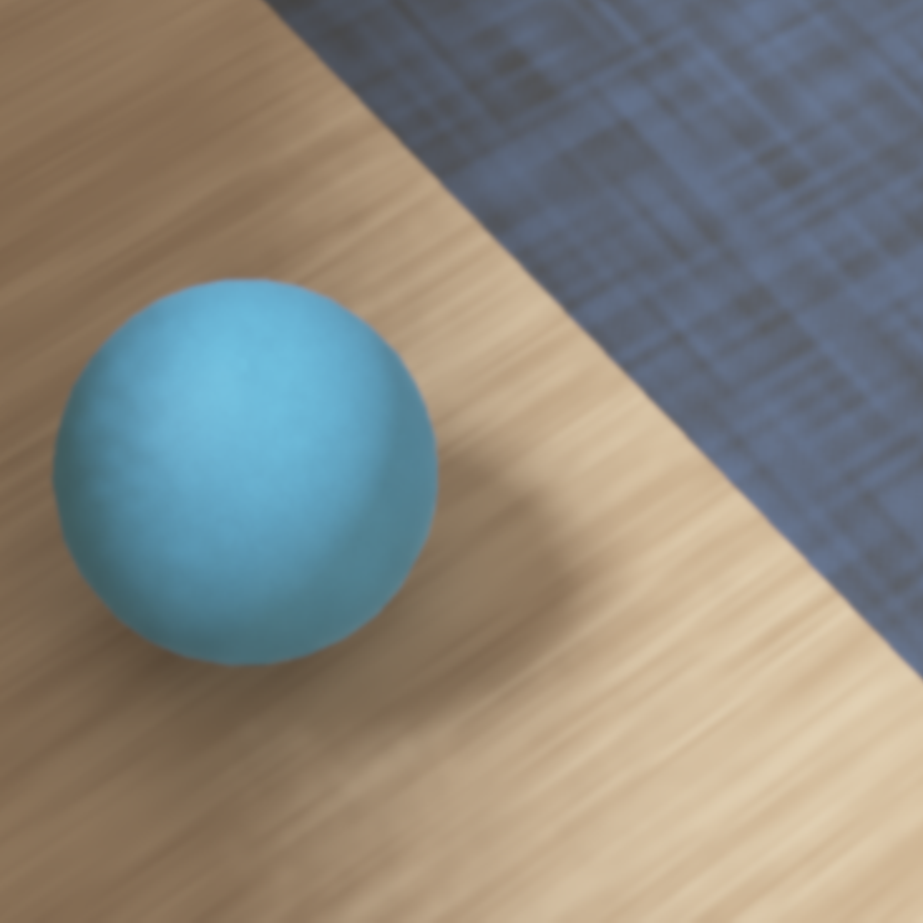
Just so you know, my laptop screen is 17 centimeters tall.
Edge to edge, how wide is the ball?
5.5 centimeters
